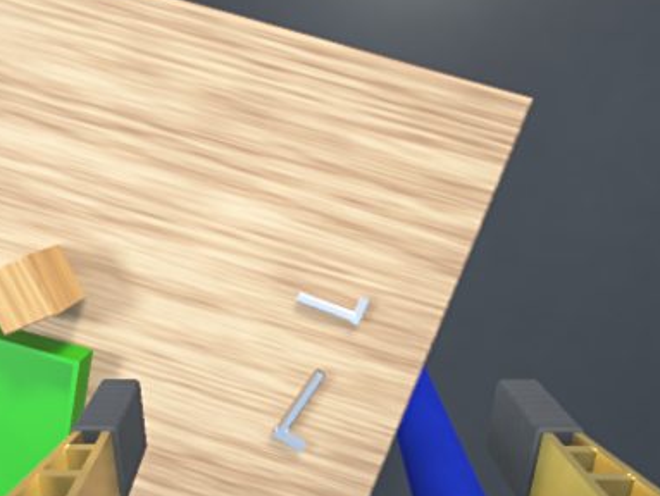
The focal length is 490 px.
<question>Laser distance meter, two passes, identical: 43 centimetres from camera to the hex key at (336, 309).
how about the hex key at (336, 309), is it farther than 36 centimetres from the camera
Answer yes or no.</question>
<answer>yes</answer>
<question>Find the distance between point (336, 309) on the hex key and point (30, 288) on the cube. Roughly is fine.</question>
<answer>26 centimetres</answer>
